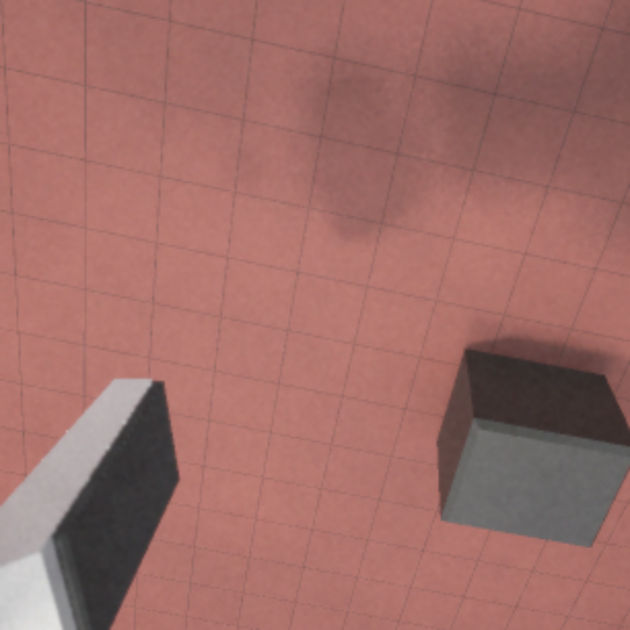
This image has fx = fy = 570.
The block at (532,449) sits 0.121 metres from the camera.
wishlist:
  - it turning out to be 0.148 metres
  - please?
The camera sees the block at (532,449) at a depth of 0.121 metres.
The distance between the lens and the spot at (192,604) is 0.21 metres.
